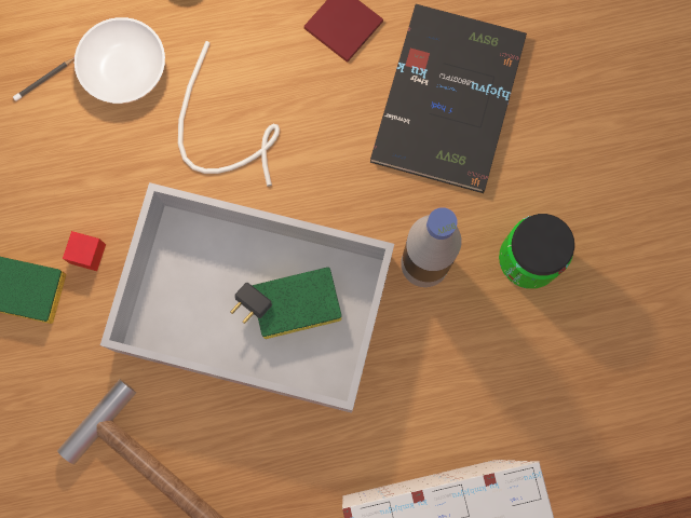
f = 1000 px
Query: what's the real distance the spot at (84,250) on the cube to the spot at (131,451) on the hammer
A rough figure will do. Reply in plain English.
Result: The Euclidean distance from the spot at (84,250) on the cube to the spot at (131,451) on the hammer measures 10 inches.
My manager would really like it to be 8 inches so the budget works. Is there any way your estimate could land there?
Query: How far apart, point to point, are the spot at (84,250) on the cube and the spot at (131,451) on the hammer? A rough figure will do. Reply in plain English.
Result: The vector from the spot at (84,250) on the cube to the spot at (131,451) on the hammer has a length of 10 inches.
